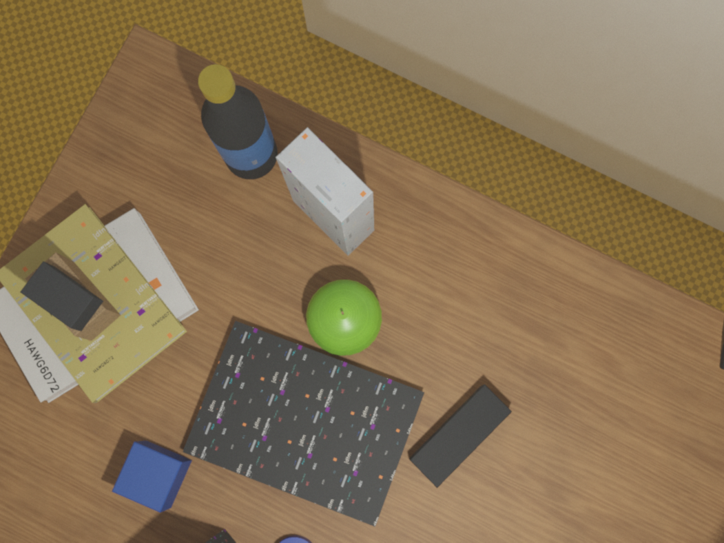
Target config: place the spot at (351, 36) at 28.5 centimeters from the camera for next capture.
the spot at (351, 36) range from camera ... 175.8 centimeters
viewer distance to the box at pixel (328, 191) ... 87.1 centimeters
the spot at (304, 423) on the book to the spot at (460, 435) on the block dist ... 16.3 centimeters
